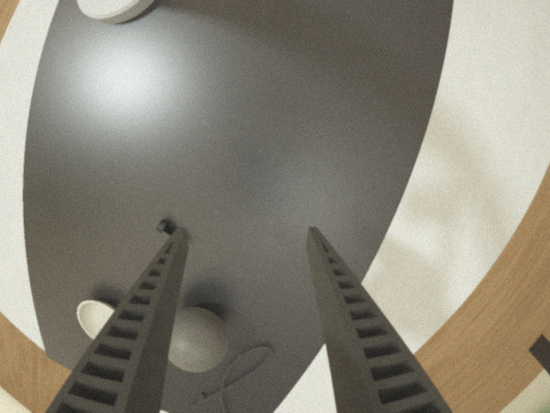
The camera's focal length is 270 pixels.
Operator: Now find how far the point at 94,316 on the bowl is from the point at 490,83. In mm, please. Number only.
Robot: 530
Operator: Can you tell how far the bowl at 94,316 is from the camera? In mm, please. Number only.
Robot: 261
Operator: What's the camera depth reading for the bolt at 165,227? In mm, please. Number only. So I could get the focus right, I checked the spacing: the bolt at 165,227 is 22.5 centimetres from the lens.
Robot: 225
